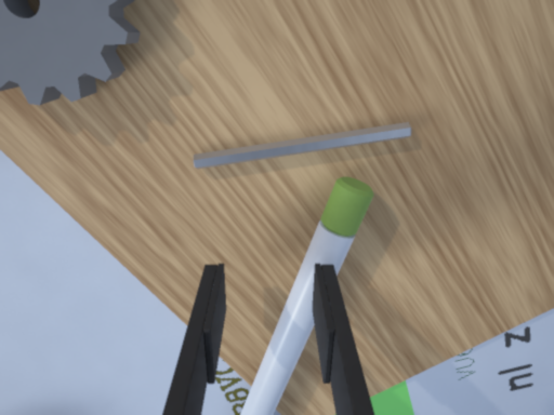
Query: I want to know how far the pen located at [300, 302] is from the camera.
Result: ~4.5 inches.
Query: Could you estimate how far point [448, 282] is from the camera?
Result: ~4.9 inches.
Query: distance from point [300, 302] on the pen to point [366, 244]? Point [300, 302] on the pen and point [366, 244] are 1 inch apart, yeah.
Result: 1 inch.
